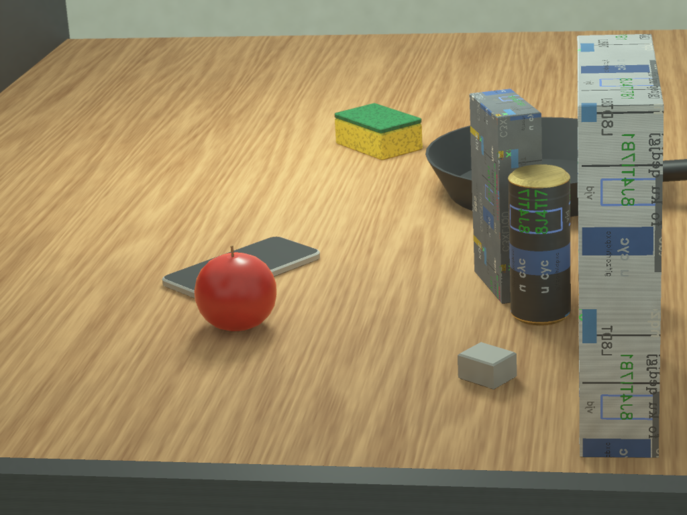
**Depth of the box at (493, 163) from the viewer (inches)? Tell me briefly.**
Around 59.5 in.

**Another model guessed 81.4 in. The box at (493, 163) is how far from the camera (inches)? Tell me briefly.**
Close to 59.5 in.

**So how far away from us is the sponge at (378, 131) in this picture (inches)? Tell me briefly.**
76.7 in, roughly.

